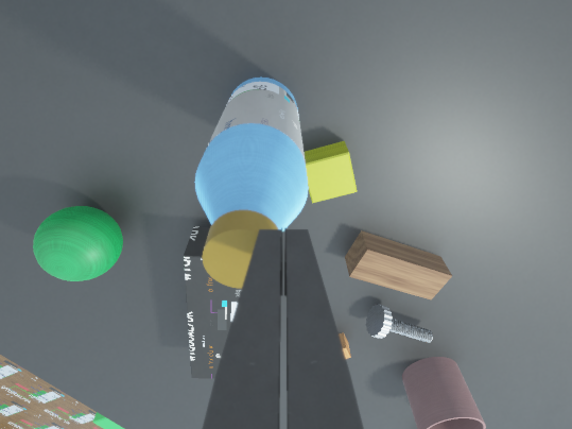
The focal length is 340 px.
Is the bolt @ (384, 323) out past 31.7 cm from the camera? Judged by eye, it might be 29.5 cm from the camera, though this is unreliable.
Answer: Yes
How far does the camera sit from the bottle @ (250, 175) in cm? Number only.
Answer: 14.8
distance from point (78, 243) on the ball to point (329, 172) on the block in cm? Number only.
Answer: 21.3
